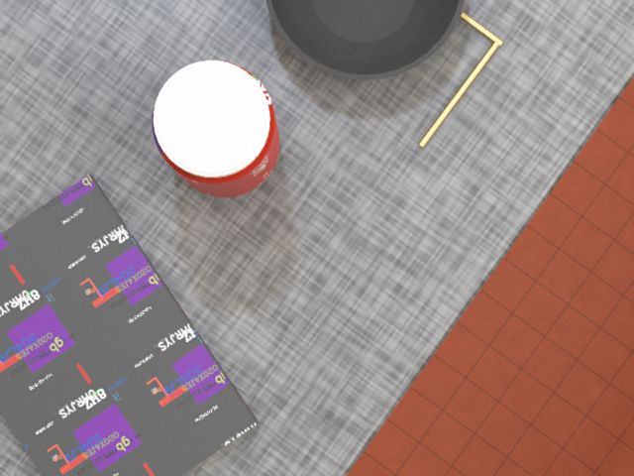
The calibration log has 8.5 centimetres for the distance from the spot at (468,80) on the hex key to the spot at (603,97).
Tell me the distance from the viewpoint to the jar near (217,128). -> 95.1 centimetres
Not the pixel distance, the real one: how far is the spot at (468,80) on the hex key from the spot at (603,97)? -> 8.5 centimetres
